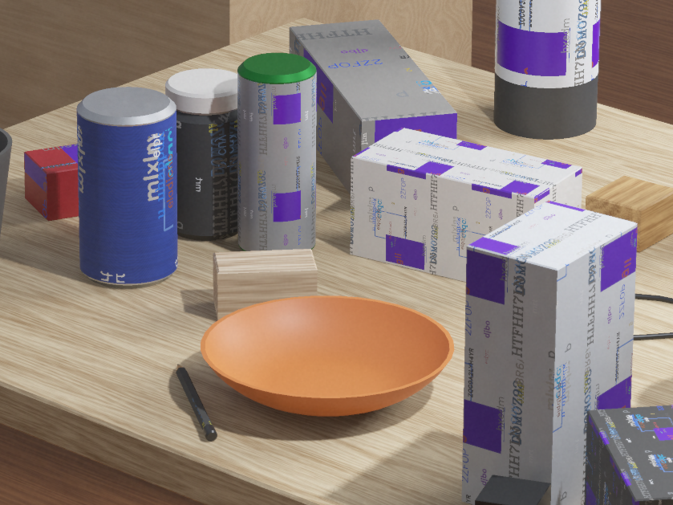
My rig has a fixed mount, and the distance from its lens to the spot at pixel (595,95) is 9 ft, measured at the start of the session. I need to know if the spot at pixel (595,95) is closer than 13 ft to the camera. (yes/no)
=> Yes.
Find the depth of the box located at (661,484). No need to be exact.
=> Depth: 7 ft.
